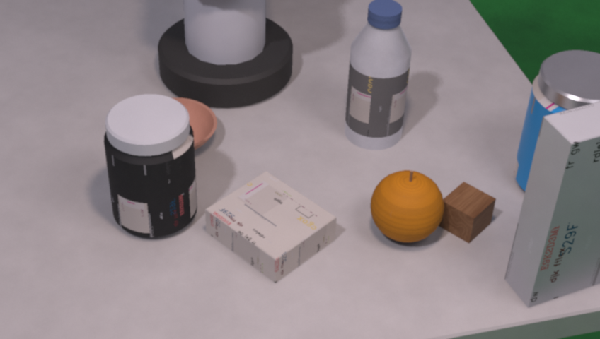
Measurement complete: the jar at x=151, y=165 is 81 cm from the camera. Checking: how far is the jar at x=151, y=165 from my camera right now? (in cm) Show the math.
Depth = 81.0 cm (given)
There's nothing to calculate: the depth is 81.0 cm.
